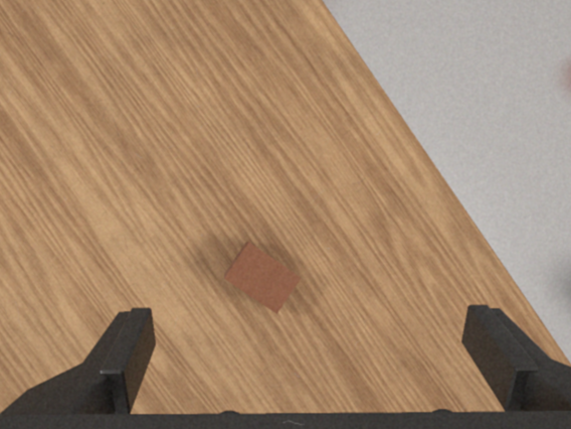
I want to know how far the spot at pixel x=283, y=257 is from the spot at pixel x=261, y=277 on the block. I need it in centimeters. 4.7 centimetres.
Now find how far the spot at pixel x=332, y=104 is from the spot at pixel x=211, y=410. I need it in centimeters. 29.3 centimetres.
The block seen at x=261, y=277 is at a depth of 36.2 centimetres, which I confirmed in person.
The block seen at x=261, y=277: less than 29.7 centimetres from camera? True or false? False.
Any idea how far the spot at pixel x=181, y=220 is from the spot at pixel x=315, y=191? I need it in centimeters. 12.2 centimetres.
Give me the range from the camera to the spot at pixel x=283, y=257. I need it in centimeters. 40.4 centimetres.
